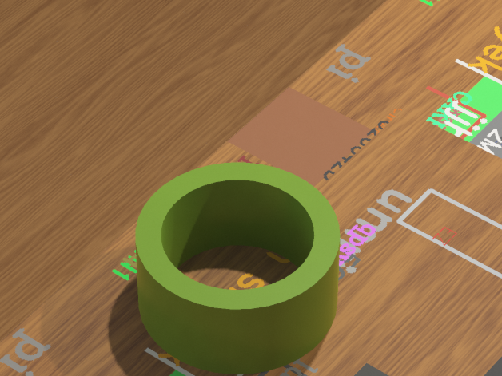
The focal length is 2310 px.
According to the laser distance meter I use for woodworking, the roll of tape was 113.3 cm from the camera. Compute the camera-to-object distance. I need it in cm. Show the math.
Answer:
Distance from the camera ≈ 113.3 cm (from the question)
Answer: 113.3 cm
